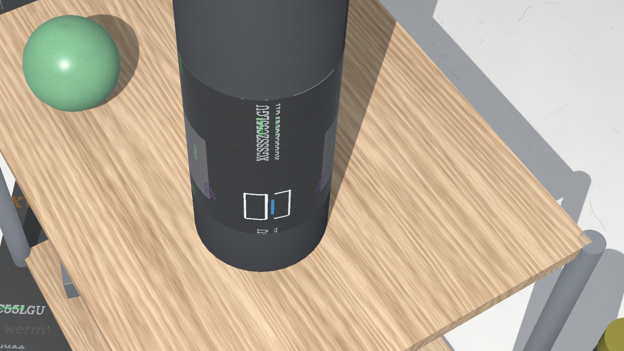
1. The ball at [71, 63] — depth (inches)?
22.8
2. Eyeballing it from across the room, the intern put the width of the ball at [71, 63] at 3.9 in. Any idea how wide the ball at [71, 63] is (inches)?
2.2
